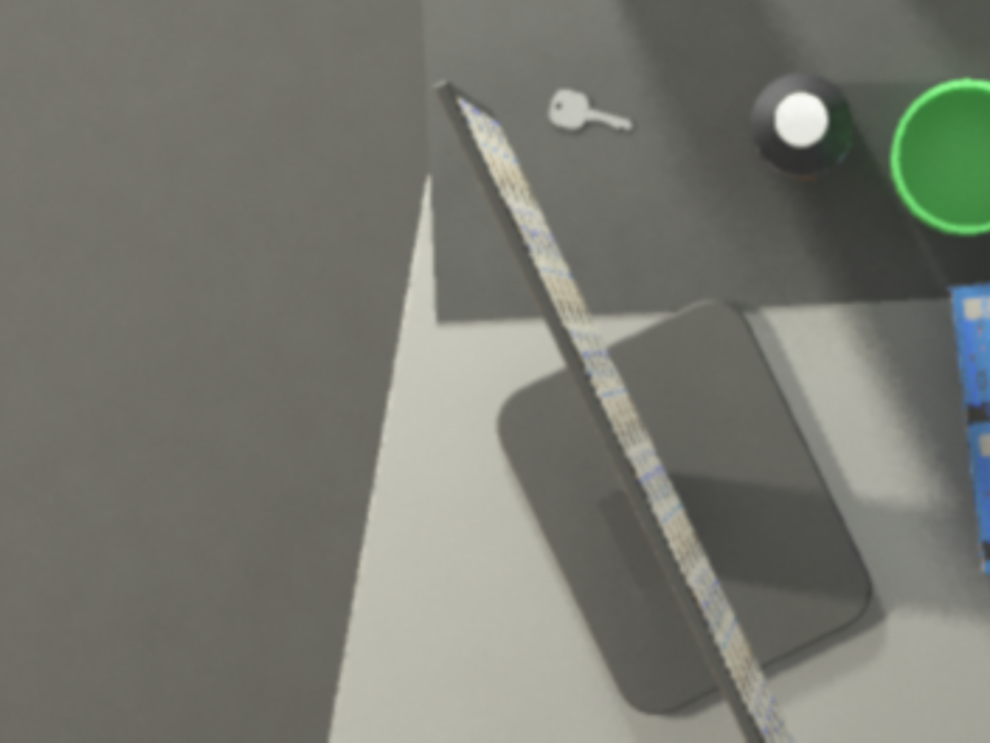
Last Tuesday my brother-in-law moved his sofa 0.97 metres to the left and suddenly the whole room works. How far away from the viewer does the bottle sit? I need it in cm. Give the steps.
Real span ≈ 5.9 cm
Edges: (752, 126), (850, 126)
Span in the image = 850 - 752 = 98 px
Focal length ≈ 4820 px
Distance = focal length * real span / span in the image = 4820 * 5.9 / 98 = 290.2 cm
